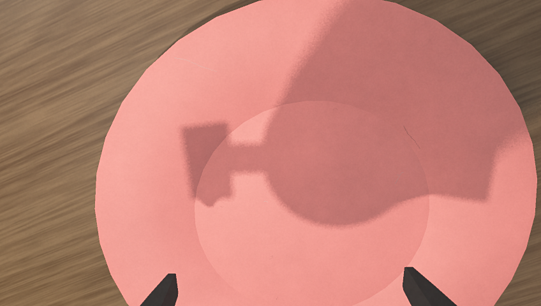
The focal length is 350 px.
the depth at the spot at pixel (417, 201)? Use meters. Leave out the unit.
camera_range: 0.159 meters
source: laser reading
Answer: 0.159
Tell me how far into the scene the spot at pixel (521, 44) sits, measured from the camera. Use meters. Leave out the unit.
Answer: 0.142
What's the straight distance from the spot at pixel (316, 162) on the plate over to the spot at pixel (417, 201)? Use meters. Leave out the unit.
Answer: 0.05
